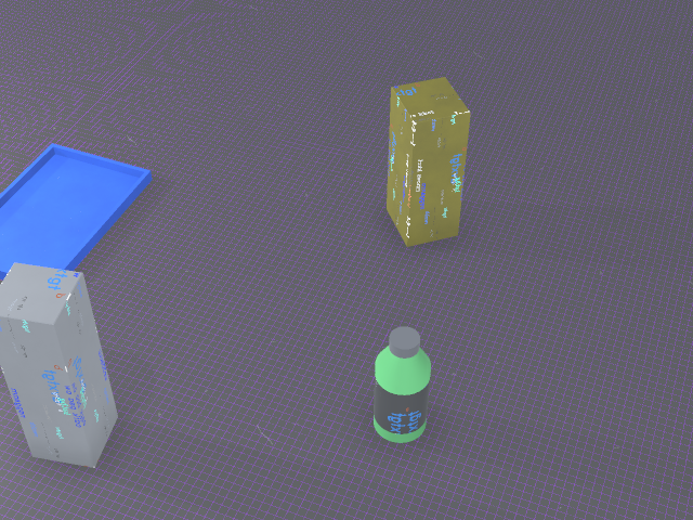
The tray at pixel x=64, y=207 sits 52.6 inches from the camera.
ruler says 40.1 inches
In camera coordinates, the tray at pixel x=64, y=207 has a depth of 40.1 inches.
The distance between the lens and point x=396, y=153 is 37.3 inches.
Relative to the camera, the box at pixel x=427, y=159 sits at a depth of 36 inches.
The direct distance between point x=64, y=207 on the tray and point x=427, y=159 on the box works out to 14.5 inches.
